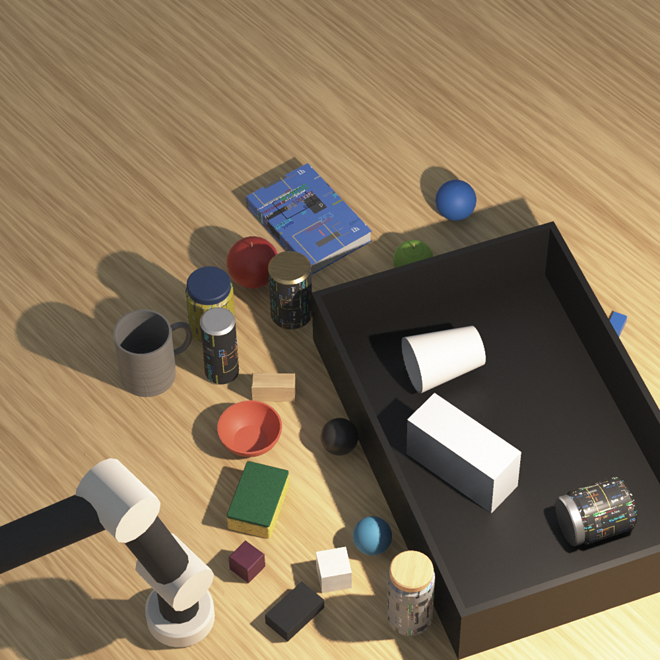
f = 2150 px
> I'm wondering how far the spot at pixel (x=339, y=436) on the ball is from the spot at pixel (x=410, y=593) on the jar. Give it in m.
Around 0.33m.
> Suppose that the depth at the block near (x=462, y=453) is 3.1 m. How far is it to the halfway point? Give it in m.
That comes to 1.55m.
